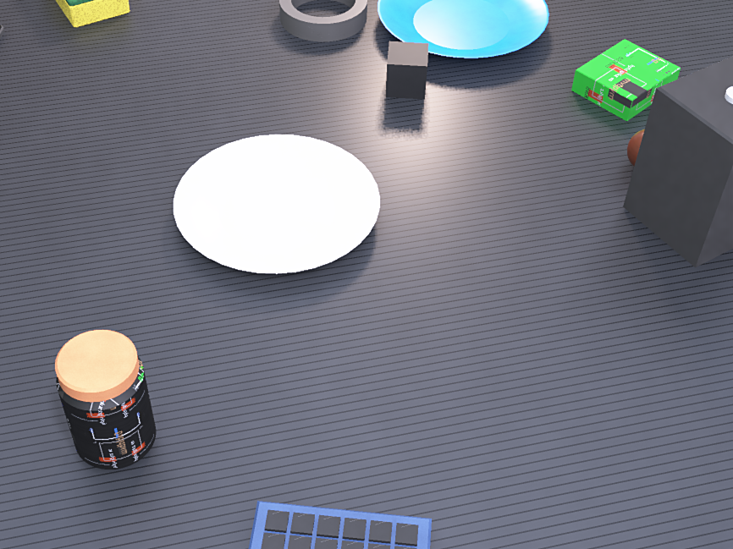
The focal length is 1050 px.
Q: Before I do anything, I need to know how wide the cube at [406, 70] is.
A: I'd put it at 4 cm.
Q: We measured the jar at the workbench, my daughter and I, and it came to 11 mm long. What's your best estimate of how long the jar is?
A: That 11 mm doesn't fit this picture. I'd estimate 11 cm.
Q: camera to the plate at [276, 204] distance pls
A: 102 cm or so.
